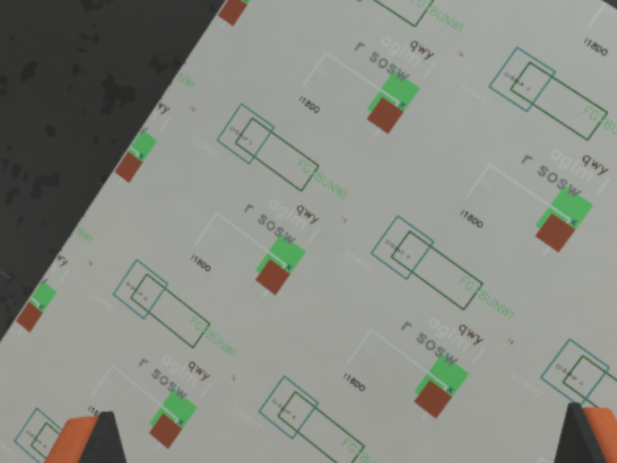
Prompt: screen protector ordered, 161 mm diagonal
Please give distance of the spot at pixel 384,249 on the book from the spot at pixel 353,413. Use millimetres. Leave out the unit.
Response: 43

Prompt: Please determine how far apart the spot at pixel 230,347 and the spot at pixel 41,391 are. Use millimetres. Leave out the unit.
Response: 58

